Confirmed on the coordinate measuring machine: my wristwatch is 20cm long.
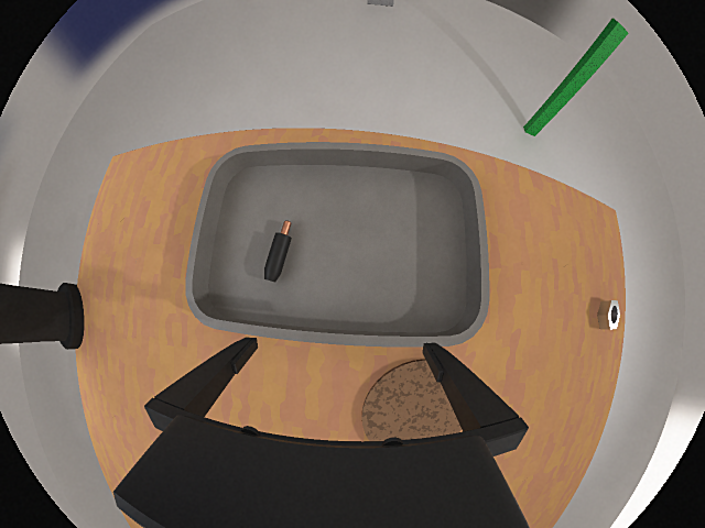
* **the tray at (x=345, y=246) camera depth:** 16.7cm
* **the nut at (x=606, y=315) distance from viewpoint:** 14.6cm
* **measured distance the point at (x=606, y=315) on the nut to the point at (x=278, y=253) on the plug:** 33cm
